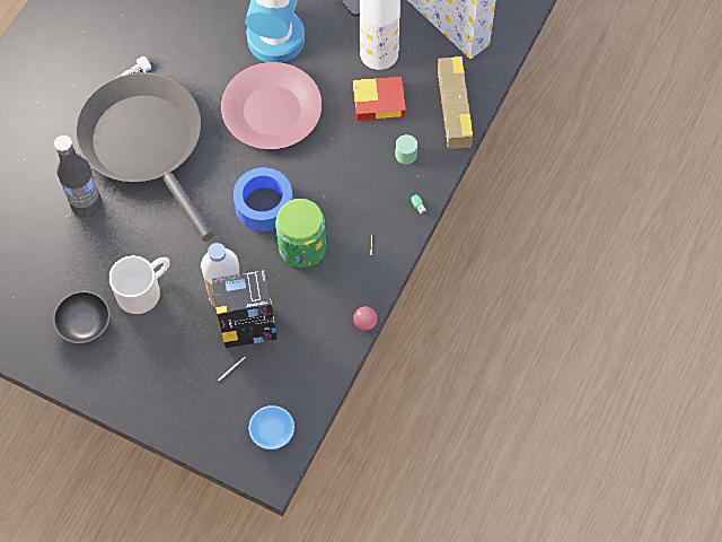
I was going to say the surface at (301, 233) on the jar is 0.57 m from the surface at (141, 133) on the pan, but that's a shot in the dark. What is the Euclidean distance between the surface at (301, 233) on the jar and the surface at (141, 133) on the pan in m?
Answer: Somewhere around 0.44 m.
